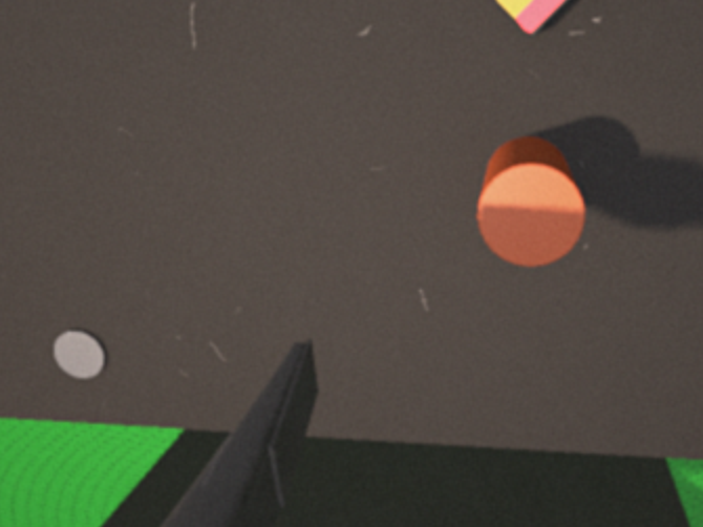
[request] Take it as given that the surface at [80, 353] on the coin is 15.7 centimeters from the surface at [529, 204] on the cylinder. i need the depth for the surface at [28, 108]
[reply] roughly 19.3 centimeters
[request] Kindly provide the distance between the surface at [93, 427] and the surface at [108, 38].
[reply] roughly 91 centimeters
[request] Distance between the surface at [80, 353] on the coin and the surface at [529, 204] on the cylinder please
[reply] 15.7 centimeters
